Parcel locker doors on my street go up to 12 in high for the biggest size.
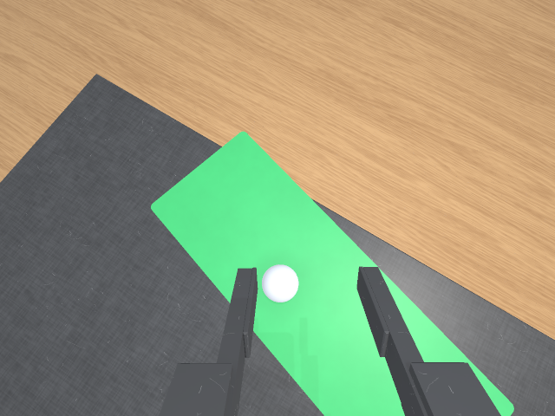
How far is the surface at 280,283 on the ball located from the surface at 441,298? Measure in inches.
10.6
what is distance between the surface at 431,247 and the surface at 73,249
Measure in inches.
56.8
